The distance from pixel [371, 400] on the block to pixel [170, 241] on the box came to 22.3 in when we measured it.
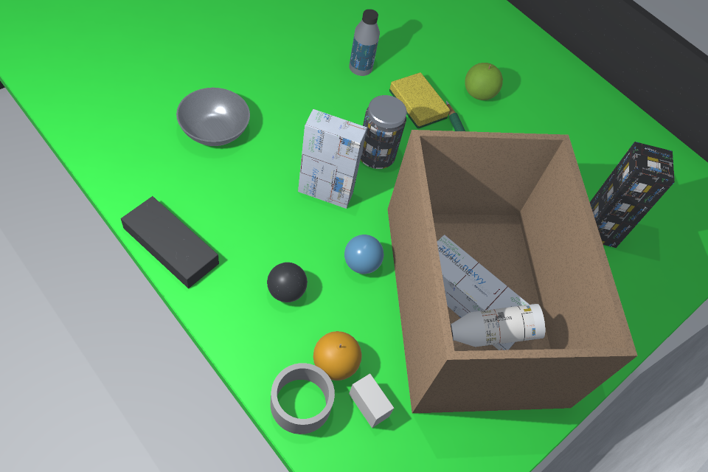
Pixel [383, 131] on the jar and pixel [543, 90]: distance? 25.1 in
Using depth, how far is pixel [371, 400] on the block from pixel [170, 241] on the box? 22.3 in
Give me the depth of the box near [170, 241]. 58.9 in
